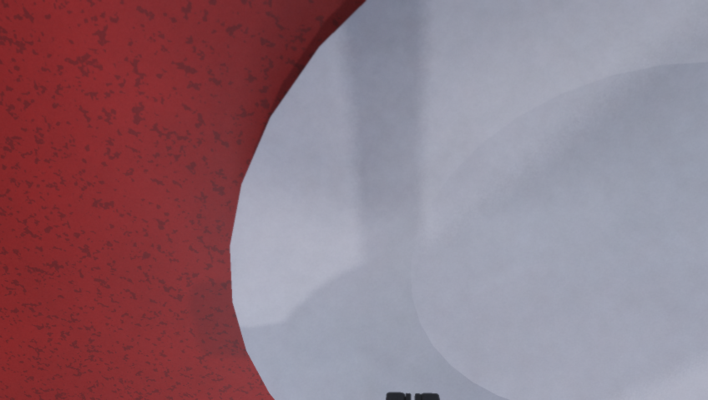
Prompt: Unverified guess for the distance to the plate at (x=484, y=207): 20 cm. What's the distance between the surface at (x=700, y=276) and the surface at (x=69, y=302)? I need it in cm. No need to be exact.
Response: 18 cm.

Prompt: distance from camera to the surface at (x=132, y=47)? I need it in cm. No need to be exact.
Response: 14 cm.

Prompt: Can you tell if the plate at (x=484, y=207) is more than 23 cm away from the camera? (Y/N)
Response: N.

